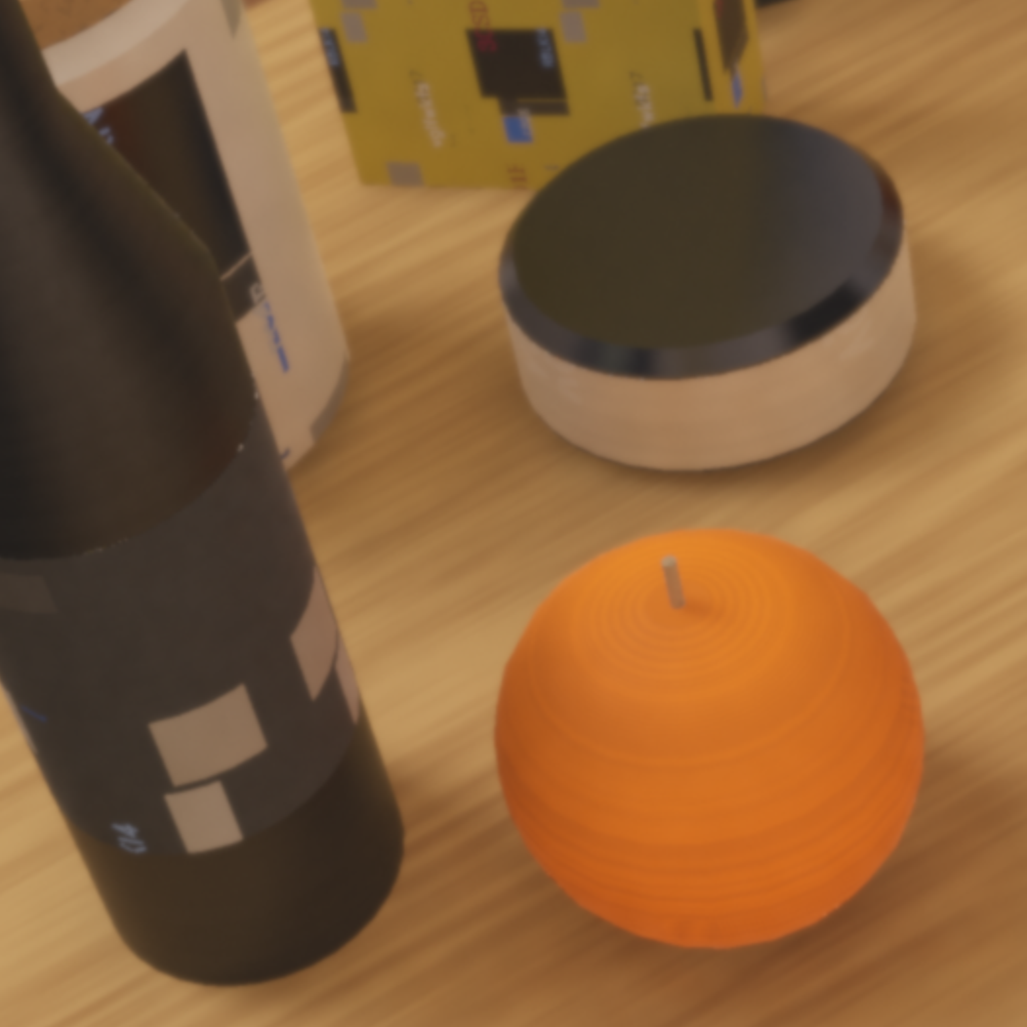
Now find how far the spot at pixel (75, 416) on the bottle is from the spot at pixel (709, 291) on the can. 7.6 inches.
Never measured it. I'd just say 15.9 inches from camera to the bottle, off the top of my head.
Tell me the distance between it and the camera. 16.2 inches.
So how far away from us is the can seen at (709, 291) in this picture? 21.8 inches.
